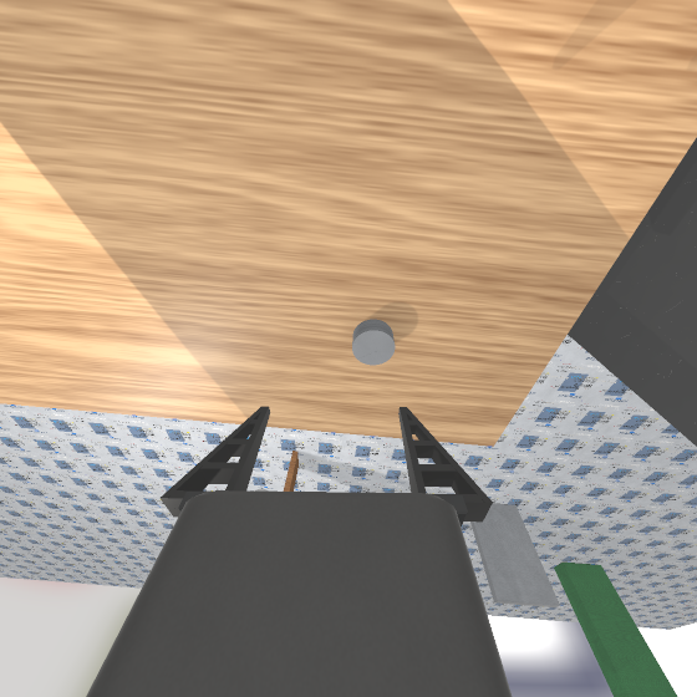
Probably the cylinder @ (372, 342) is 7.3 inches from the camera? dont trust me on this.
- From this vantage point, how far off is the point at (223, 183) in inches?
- 7.7 inches or so.
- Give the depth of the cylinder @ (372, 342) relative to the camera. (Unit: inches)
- Roughly 9.7 inches.
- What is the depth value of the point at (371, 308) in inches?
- Approximately 9.8 inches.
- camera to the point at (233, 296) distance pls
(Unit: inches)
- Approximately 9.8 inches.
